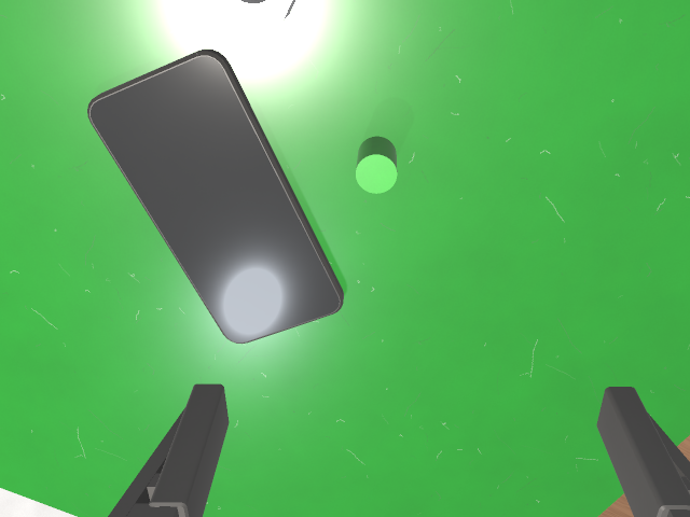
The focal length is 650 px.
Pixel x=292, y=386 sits 383mm from the camera.
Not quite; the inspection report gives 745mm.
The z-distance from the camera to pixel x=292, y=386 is 745mm.
